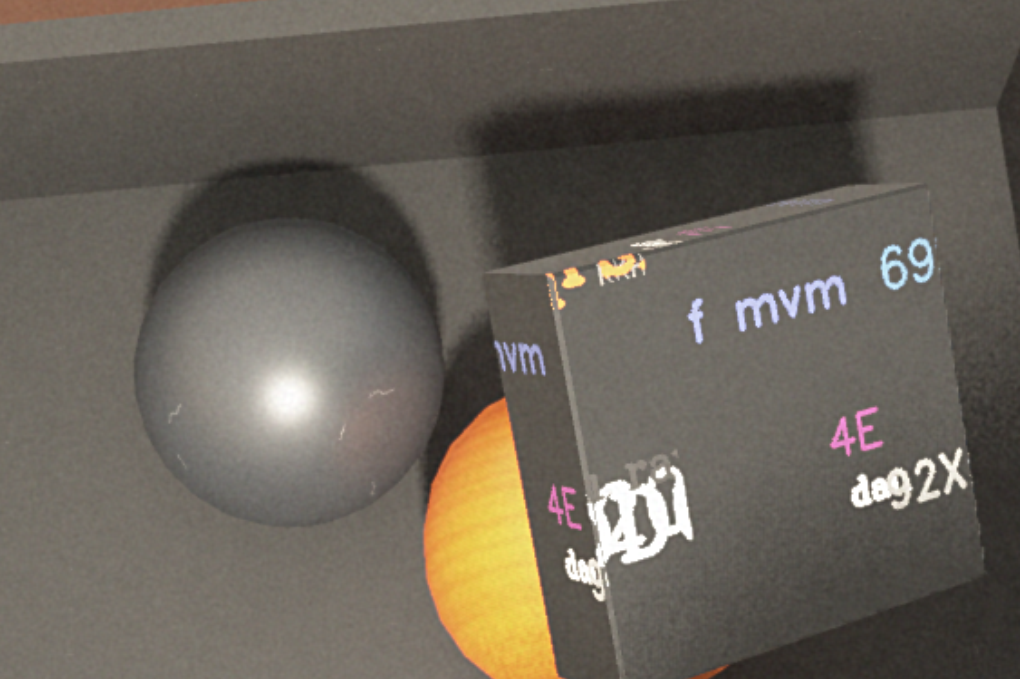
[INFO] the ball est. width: 6cm
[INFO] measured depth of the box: 41cm
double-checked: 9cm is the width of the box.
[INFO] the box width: 9cm
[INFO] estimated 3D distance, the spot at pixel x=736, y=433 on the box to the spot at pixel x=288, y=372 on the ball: 10cm
